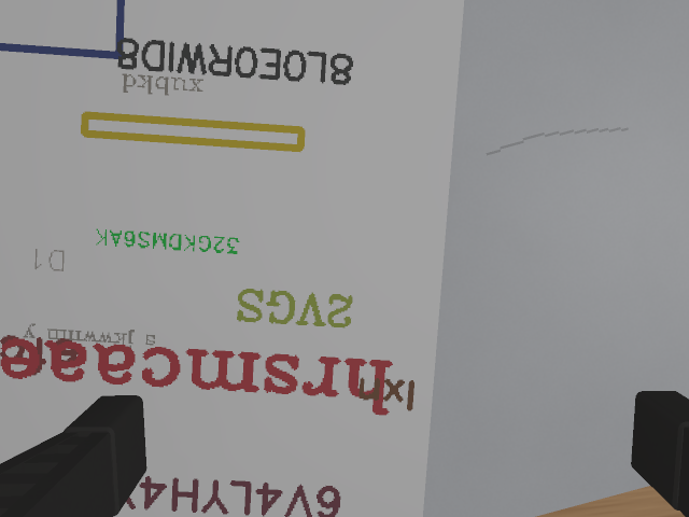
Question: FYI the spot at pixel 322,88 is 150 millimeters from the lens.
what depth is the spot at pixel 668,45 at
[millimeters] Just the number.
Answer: 151

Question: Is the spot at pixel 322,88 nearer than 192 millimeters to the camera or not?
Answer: yes

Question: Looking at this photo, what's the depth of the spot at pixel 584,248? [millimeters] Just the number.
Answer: 155

